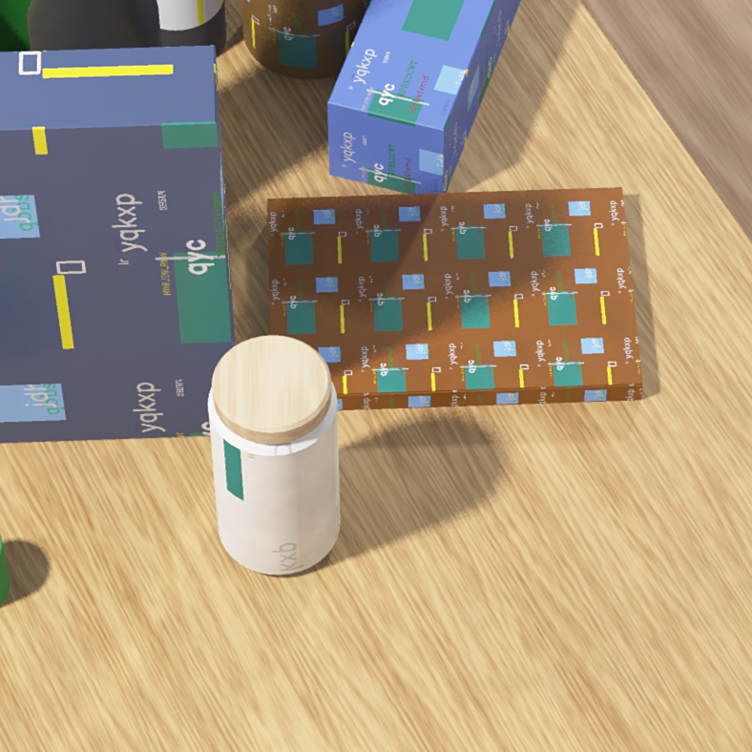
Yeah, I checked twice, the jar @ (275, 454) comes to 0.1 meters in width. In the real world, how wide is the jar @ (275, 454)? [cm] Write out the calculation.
Physical size ≈ 10.0 cm (from the question)
No estimate is needed, so the answer is 10.0 cm.
